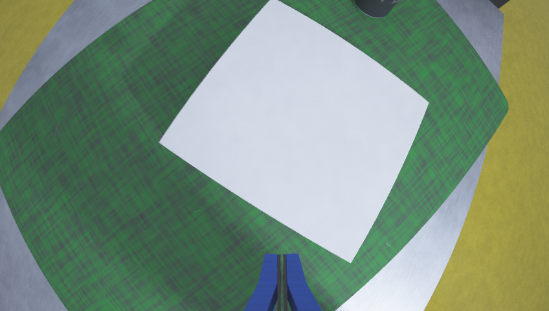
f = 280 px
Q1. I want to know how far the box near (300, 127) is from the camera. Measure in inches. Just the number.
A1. 8.2

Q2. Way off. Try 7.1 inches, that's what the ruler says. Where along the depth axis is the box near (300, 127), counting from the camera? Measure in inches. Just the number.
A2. 7.1

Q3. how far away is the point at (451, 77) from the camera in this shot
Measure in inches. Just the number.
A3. 10.9

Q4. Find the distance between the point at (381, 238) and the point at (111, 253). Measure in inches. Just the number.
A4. 9.8

